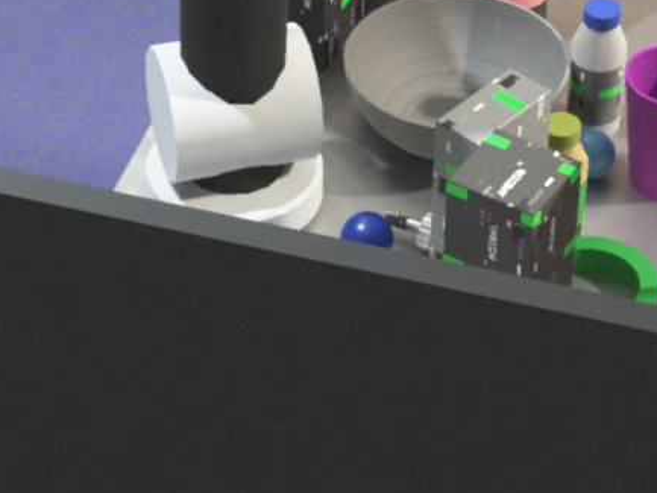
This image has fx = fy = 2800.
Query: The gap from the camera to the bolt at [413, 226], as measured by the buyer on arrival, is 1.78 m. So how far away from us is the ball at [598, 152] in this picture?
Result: 1.82 m
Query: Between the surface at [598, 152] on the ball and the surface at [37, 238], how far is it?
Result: 0.68 m
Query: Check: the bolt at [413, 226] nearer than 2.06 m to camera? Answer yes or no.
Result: yes
